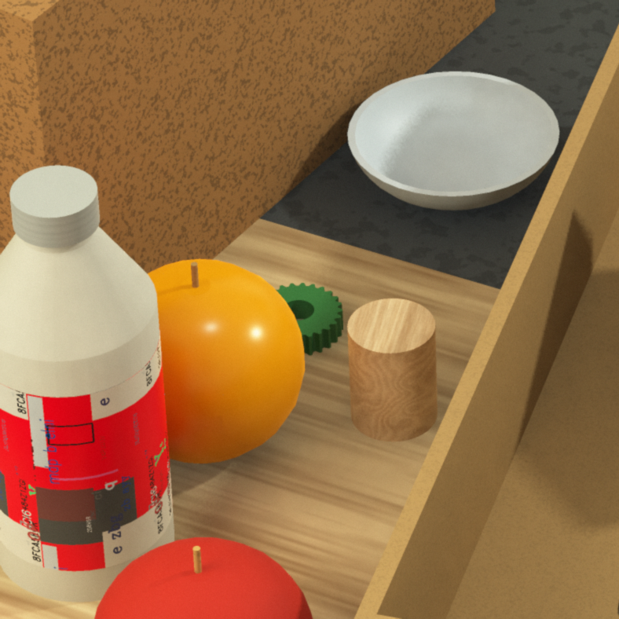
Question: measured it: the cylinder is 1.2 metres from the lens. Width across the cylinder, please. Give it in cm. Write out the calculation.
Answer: Distance from the camera ≈ 120.0 cm (given)
Edge pixels: (350, 371), (436, 368)
Apparent size = √((436 − 350)² + (371 − 368)²) = 86 px
Focal length ≈ 4390 px
Actual size = distance from the camera × apparent size ÷ focal length = 120.0 × 86 ÷ 4390 = 2.4 cm
